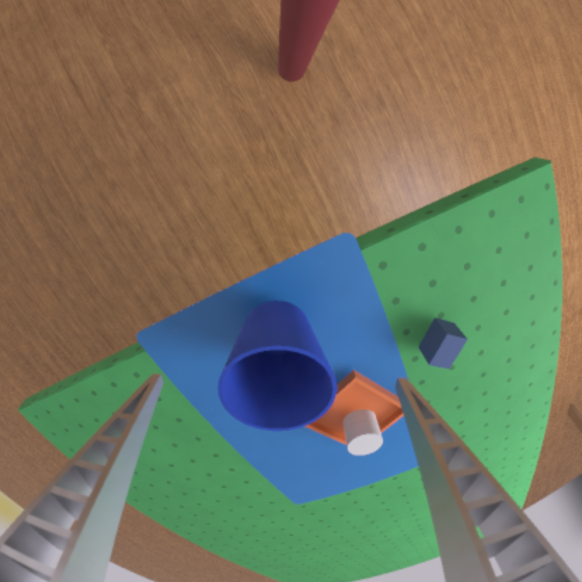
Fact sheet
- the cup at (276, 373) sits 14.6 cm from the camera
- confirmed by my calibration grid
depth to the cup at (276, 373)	14.6 cm
